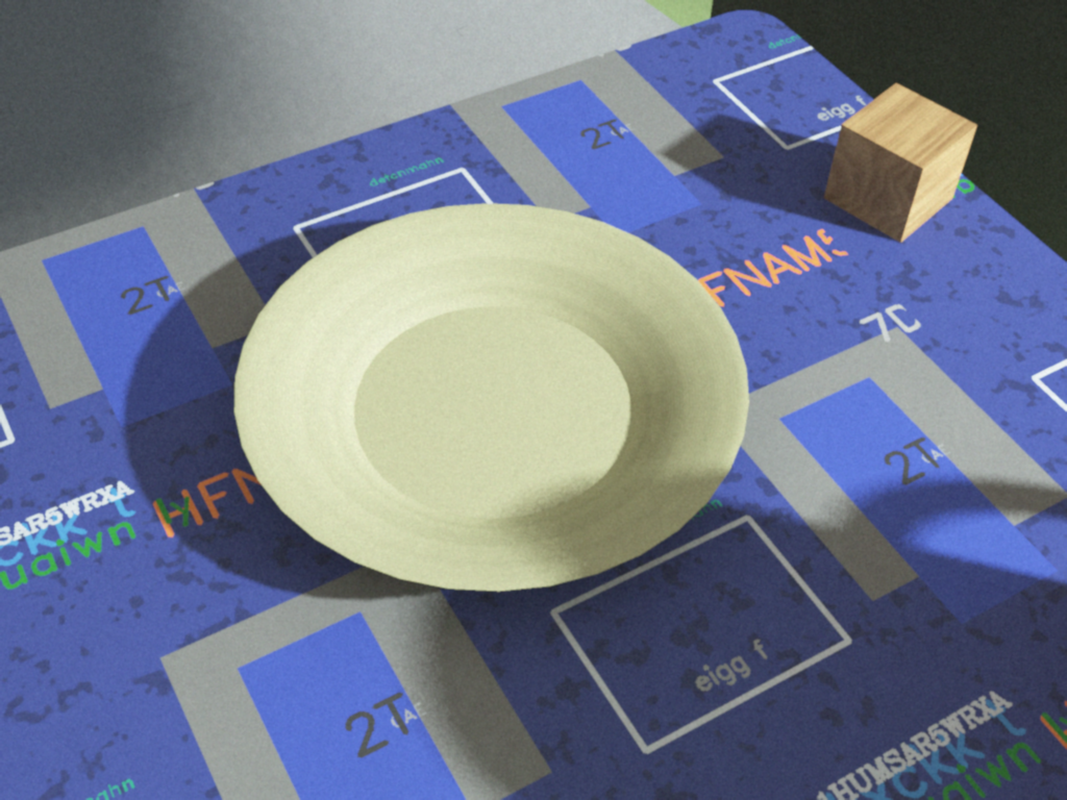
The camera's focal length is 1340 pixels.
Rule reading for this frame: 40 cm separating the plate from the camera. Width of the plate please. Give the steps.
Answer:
Depth = 40.0 cm (as stated)
Edge pixels: (236, 385), (747, 408)
Size in pixels = √((747 - 236)² + (408 - 385)²) = 512 px
Physical size = depth · size in pixels / focal length = 40.0 · 512 / 1340 = 15.3 cm
